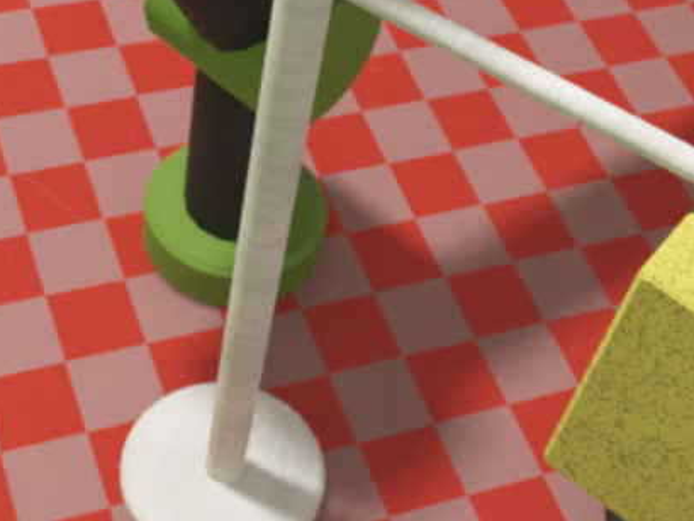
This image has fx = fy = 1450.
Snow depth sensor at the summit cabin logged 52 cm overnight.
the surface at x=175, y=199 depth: 81.6 cm
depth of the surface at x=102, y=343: 79.3 cm
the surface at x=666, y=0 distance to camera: 103.8 cm
